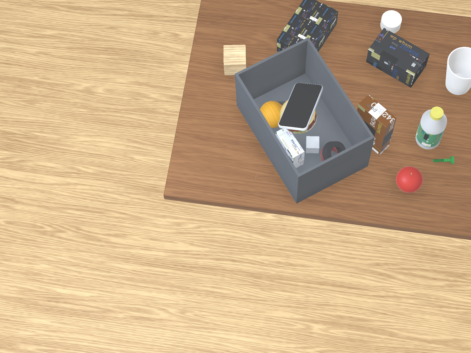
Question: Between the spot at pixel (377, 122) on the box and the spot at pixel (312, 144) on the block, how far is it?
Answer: My estimate is 0.19 meters.

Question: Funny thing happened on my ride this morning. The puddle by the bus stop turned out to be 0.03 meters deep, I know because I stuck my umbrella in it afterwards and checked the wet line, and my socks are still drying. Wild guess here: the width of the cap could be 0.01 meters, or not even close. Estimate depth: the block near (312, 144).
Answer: Depth: 2.43 meters.

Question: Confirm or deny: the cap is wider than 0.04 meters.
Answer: yes

